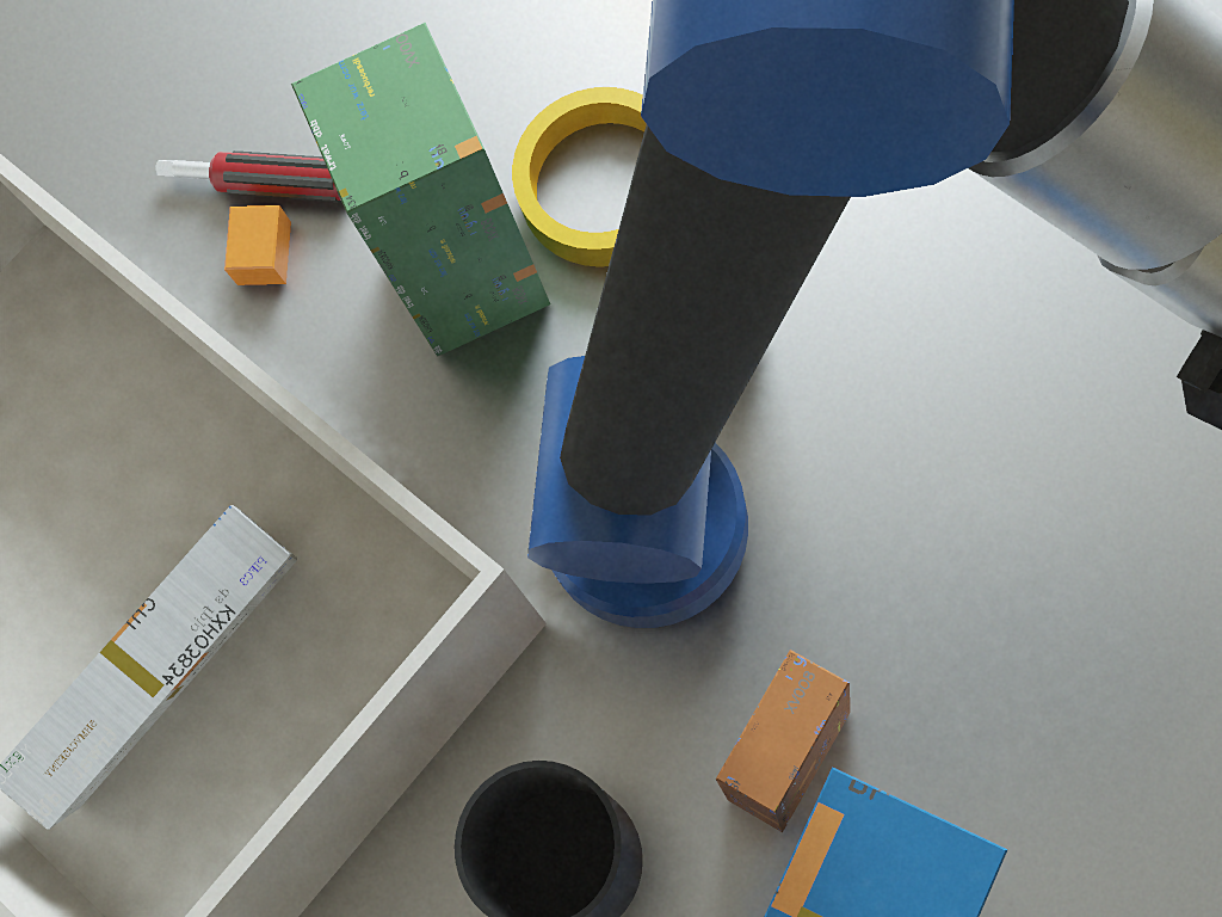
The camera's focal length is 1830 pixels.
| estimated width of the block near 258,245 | 3.2 cm |
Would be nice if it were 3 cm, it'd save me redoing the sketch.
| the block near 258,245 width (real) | 3.2 cm |
